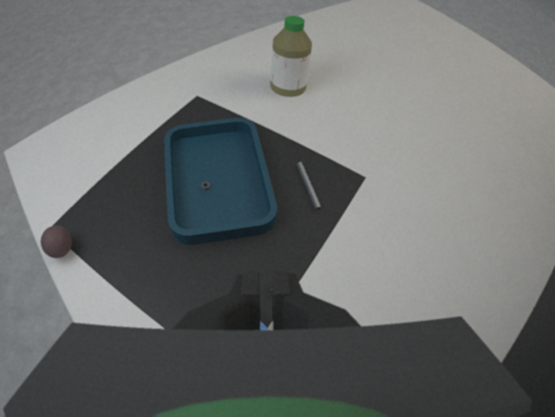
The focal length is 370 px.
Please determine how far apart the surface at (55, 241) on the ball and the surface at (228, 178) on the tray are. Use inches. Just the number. 9.1
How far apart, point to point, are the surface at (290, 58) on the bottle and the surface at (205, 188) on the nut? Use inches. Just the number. 9.3
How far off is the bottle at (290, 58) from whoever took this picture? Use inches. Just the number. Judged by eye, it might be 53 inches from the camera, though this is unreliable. 20.6
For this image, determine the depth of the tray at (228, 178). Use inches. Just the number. 18.8
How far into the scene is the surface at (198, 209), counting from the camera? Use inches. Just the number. 17.6
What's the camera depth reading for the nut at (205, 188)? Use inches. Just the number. 18.1
